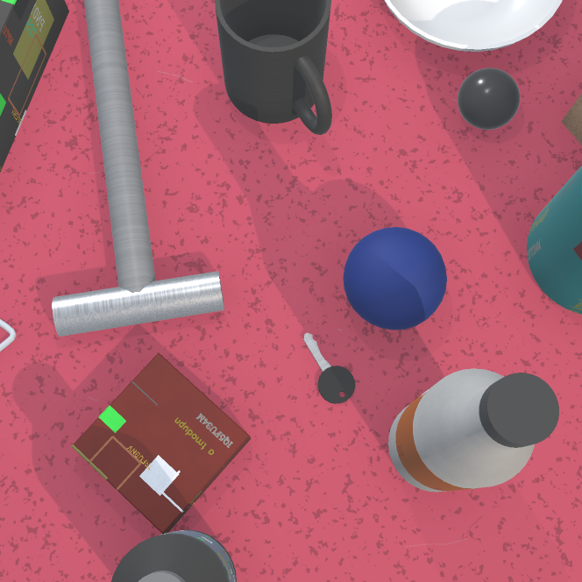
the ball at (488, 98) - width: 1.6 in.
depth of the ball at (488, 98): 25 in.
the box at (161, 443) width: 3.1 in.
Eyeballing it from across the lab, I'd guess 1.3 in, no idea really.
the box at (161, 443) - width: 3.1 in.
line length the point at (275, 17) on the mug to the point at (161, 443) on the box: 12 in.
